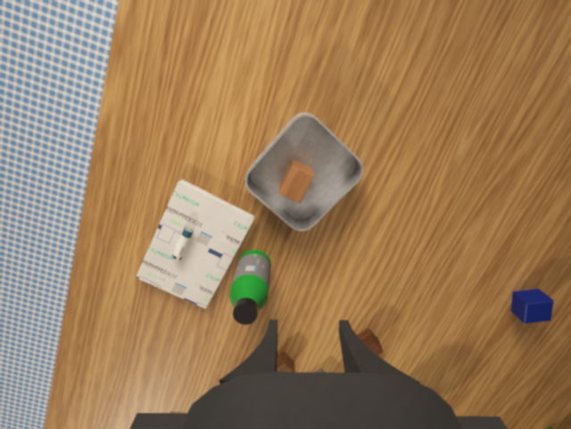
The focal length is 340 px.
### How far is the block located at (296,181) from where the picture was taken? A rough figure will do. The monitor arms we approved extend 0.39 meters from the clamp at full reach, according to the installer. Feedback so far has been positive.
around 0.44 meters

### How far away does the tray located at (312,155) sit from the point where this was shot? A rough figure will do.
around 0.47 meters

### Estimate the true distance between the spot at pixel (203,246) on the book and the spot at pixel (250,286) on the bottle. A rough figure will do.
around 0.12 meters

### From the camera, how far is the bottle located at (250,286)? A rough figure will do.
around 0.43 meters

